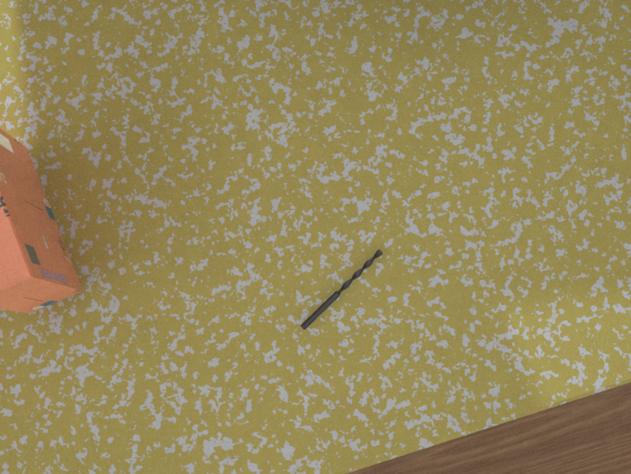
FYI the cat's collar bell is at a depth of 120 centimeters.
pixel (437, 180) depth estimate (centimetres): 45.6
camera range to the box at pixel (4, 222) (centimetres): 36.8
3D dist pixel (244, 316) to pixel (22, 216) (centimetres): 11.7
